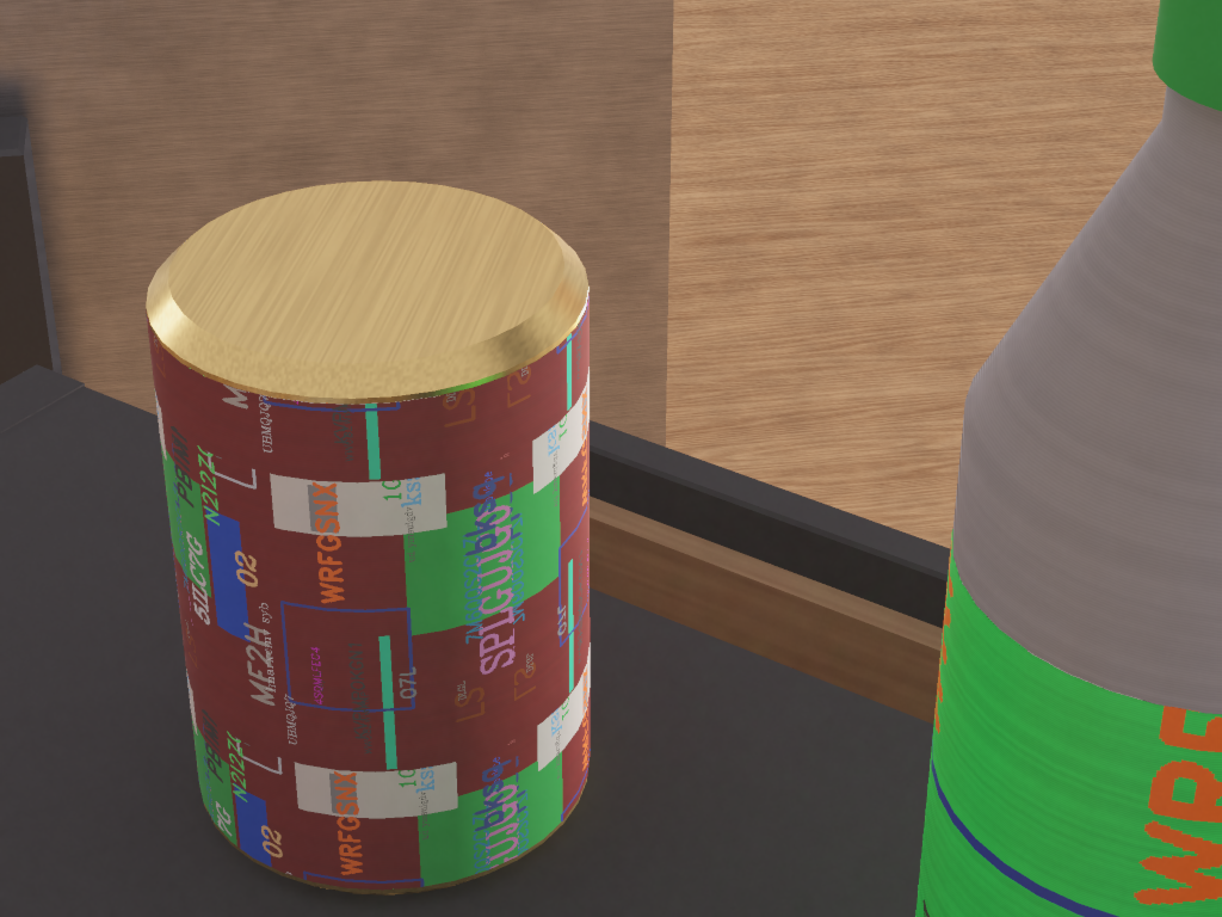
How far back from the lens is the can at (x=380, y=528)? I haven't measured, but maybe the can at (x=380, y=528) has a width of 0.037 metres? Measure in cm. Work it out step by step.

True size ≈ 7.2 cm
Edge pixels: (174, 560), (588, 514)
Apparent size = √((588 - 174)² + (560 - 514)²) = 417 px
Focal length ≈ 2390 px
Depth = focal length · true size / apparent size = 2390 · 7.2 / 417 = 41.3 cm
